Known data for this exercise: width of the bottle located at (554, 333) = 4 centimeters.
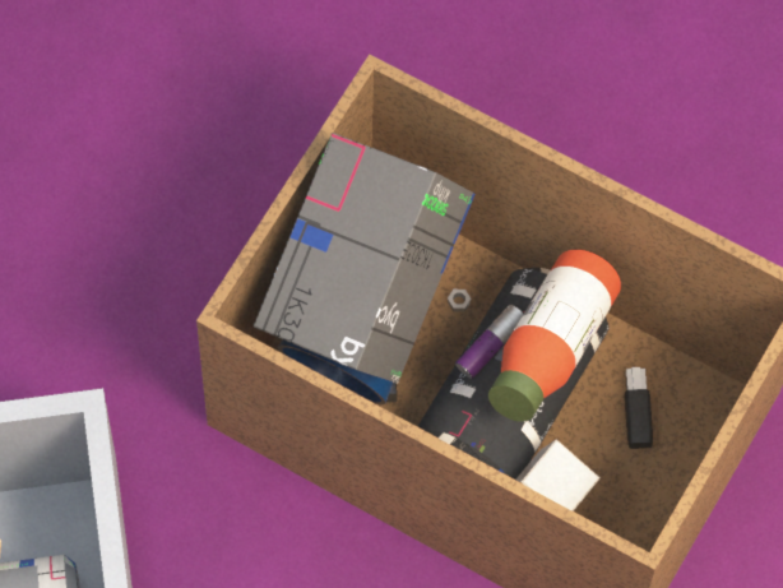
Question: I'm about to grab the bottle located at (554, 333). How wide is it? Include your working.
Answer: Actual span ≈ 4.0 cm (as stated)
No estimate is needed, so the answer is 4.0 cm.
